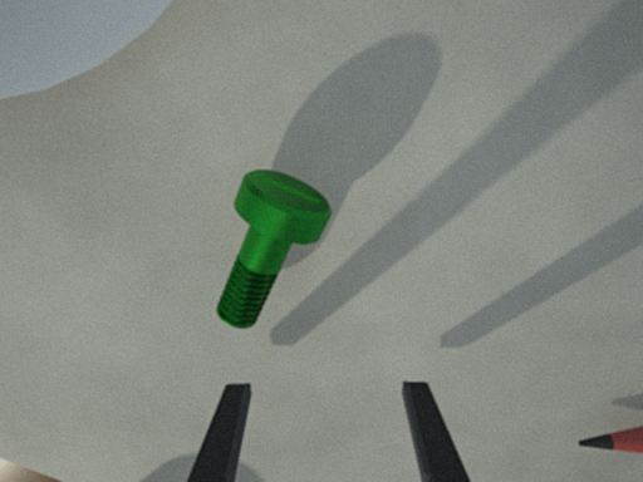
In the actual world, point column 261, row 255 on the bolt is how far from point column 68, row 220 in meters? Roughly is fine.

Looks like 0.06 m.

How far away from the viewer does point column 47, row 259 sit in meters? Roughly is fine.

Close to 0.13 m.

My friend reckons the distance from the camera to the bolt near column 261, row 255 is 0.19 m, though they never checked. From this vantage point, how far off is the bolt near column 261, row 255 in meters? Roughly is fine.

Estimated at 0.11 m.

